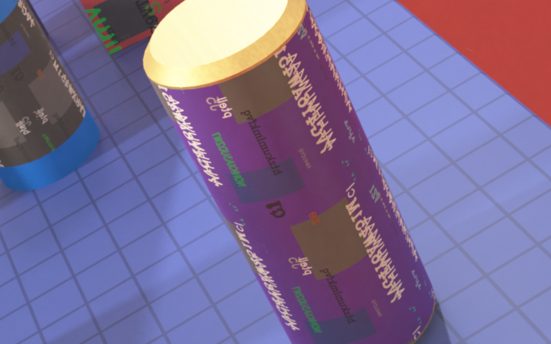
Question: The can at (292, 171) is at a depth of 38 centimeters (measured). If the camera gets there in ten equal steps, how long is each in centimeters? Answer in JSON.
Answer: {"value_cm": 3.8}

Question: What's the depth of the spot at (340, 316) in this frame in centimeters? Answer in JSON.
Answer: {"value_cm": 41.1}

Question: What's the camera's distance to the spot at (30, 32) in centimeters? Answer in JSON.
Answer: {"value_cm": 55.5}

